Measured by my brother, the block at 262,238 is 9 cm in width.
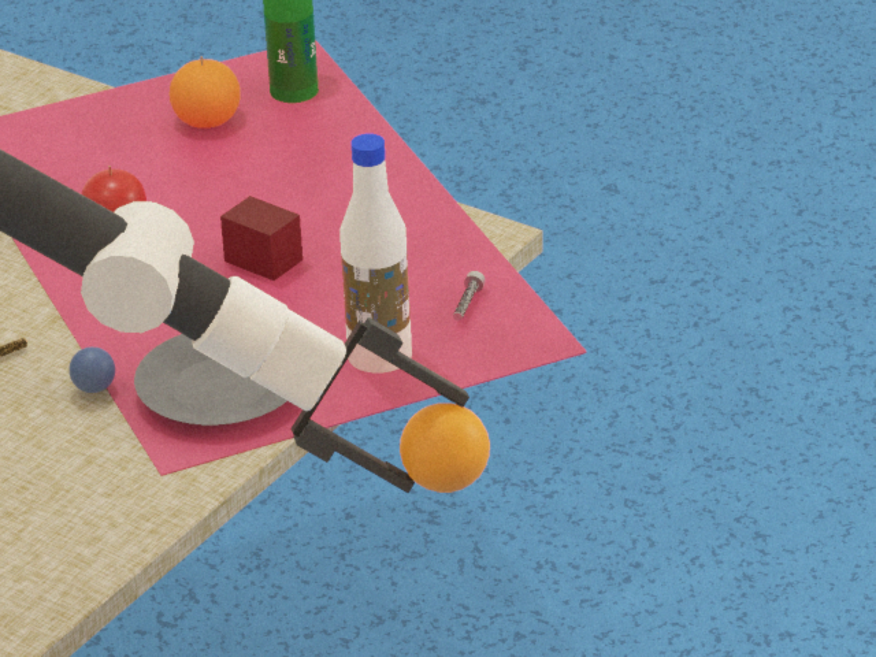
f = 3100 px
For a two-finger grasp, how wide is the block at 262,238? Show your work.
Real size ≈ 9.0 cm (as stated)
No estimate is needed, so the answer is 9.0 cm.
